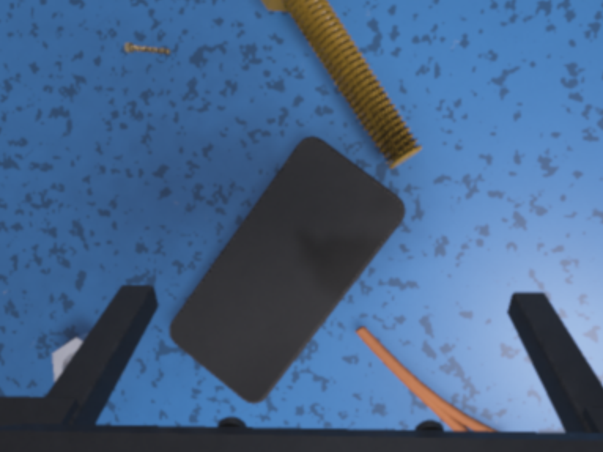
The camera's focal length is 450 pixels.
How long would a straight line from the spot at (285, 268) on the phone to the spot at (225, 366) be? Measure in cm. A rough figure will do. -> 7 cm.
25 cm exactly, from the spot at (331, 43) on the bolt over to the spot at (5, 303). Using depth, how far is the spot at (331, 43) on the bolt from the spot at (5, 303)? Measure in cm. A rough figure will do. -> 25 cm.
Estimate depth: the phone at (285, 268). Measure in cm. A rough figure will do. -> 24 cm.
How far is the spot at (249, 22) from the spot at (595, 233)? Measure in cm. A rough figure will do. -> 21 cm.
